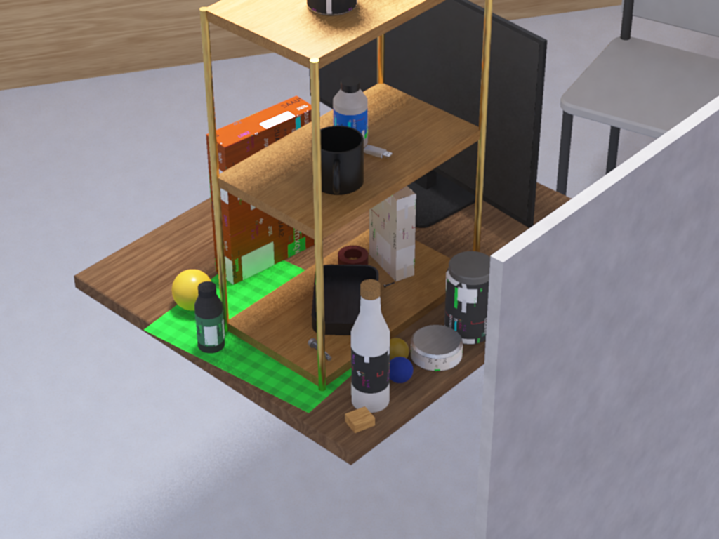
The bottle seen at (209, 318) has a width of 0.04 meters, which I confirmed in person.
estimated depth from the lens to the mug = 2.19 meters.
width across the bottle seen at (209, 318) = 0.04 meters.
